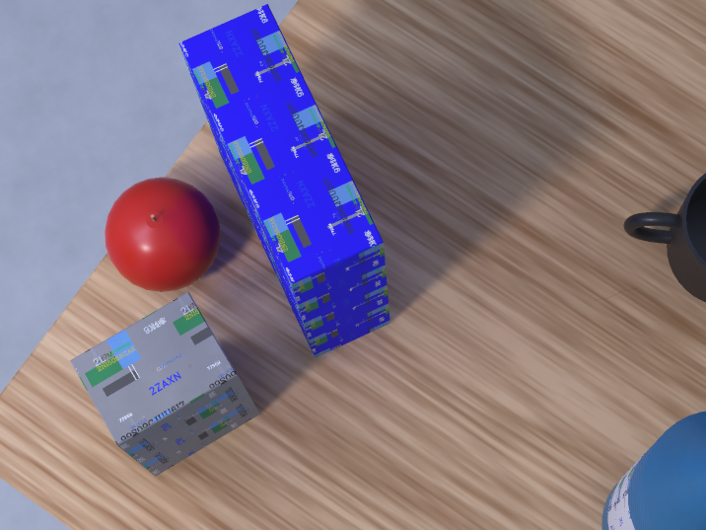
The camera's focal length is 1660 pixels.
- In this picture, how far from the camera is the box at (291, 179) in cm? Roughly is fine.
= 101
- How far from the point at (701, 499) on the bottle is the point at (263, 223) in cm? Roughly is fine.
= 31
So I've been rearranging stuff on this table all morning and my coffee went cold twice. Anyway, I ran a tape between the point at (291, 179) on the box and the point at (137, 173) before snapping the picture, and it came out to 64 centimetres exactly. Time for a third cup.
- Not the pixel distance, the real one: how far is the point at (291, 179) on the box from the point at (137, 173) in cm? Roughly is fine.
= 64
